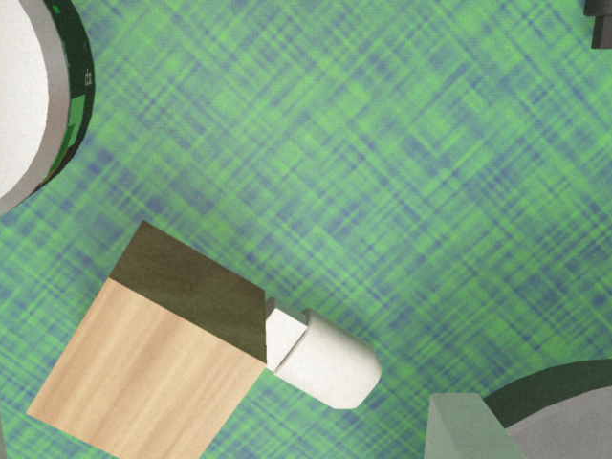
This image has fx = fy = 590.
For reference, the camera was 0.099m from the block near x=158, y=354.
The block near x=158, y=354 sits 0.099m from the camera.
